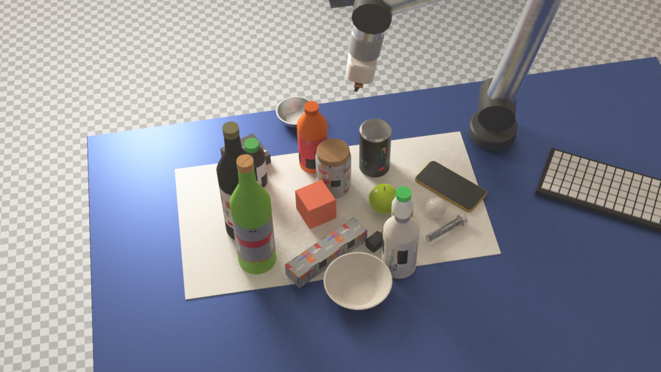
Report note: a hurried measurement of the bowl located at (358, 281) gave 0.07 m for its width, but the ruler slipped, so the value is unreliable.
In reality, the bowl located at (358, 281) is 0.13 m wide.
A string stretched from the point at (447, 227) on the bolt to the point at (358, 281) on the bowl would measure 0.22 m.
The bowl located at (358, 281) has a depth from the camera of 1.88 m.
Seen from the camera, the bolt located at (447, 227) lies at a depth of 1.94 m.
